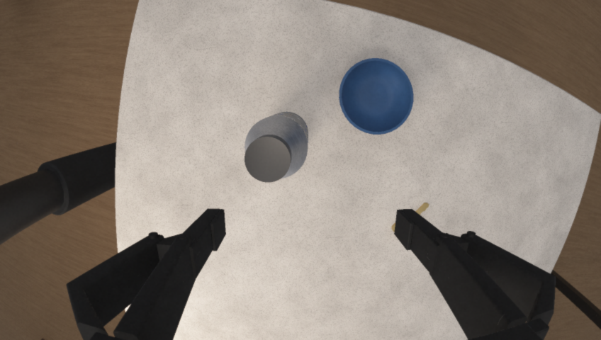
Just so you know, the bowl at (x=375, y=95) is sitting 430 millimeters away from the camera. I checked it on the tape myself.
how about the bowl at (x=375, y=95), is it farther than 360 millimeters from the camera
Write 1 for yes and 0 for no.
1
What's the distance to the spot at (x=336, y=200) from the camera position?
476 millimeters
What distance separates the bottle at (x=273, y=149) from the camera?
245 millimeters
